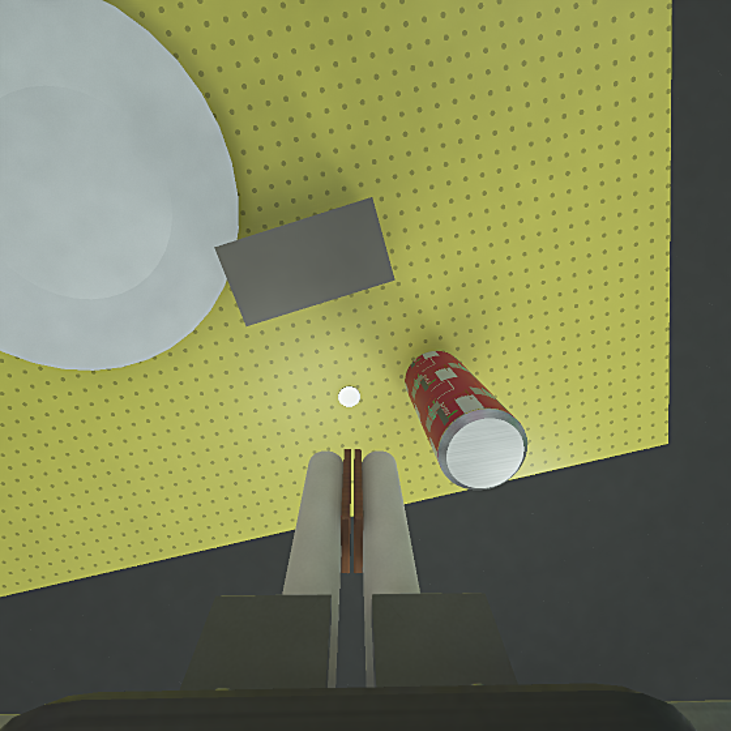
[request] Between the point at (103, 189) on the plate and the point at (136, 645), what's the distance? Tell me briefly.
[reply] approx 1.523m
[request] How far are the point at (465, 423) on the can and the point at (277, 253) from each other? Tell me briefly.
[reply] About 0.151m apart.
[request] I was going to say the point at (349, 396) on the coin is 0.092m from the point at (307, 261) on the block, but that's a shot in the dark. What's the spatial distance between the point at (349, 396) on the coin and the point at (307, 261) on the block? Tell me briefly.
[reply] Roughly 0.142m in a straight line.
